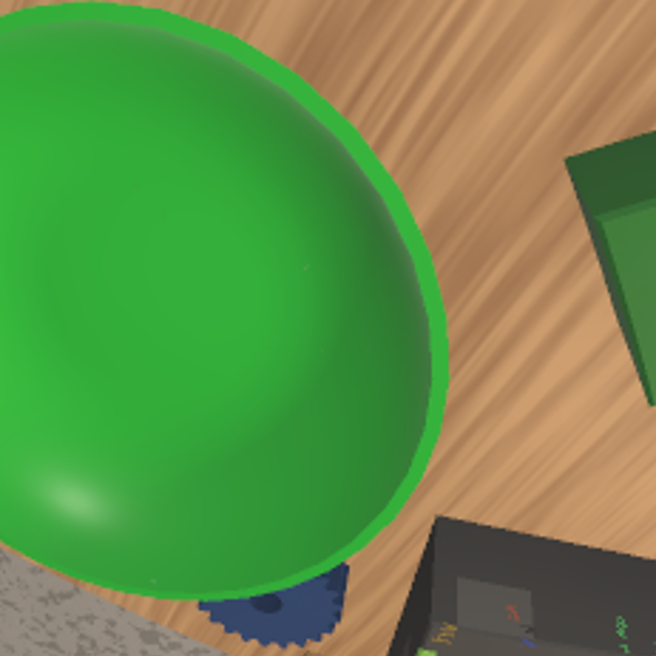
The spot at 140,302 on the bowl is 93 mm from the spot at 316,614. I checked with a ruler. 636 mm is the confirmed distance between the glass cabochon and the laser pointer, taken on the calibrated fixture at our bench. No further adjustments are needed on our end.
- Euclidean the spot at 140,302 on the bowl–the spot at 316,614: 93 mm.
